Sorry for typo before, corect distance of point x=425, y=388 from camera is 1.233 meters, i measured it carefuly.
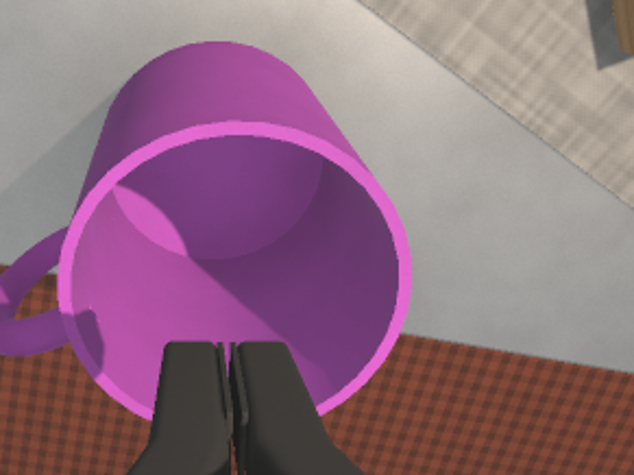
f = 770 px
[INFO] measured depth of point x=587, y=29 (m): 0.243
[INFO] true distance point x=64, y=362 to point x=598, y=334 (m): 0.964
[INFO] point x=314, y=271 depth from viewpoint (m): 0.217
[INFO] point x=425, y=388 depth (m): 1.233
